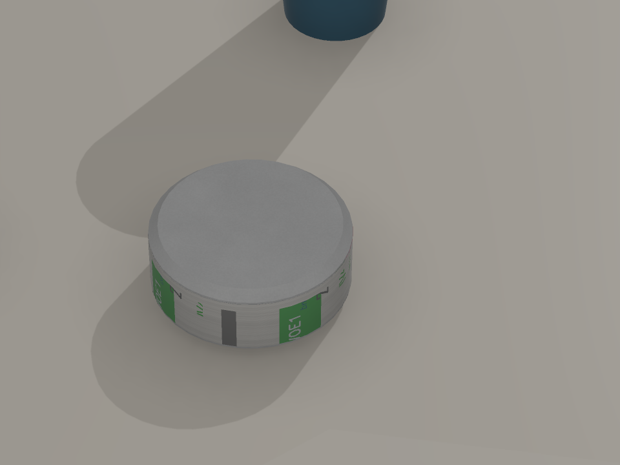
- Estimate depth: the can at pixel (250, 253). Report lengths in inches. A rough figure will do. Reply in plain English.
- Maybe 37 inches.
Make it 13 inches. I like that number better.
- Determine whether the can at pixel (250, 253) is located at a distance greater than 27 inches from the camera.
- Yes
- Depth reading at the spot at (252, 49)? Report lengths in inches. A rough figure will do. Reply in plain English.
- About 43 inches.
